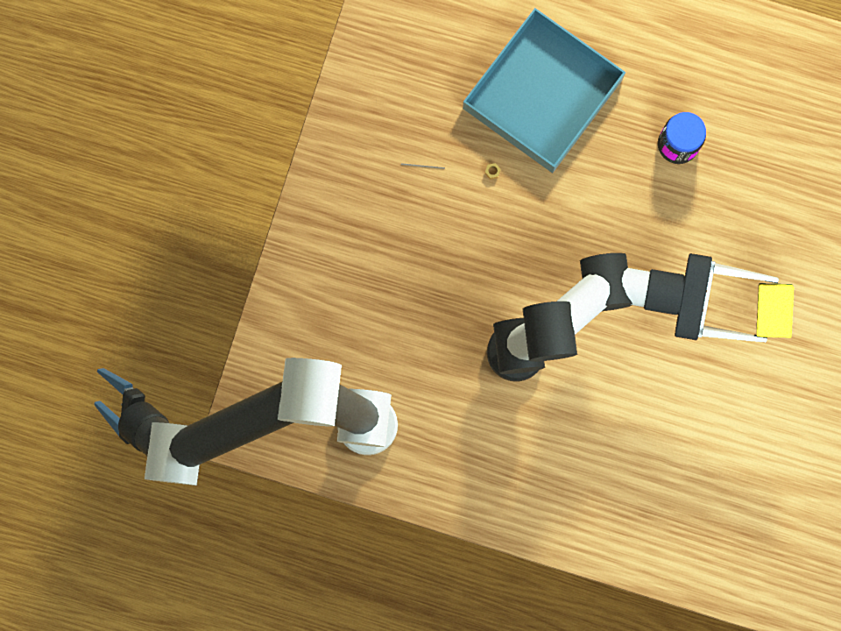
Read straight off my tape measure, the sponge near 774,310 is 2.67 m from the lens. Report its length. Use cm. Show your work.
Depth = 267.0 cm (your figure)
Edge pixels: (773, 337), (776, 284)
Size in the image = √((776 - 773)² + (337 - 284)²) = 53 px
Focal length ≈ 1570 px
Actual size = depth × size in the image / focal length = 267.0 × 53 / 1570 = 9.0 cm
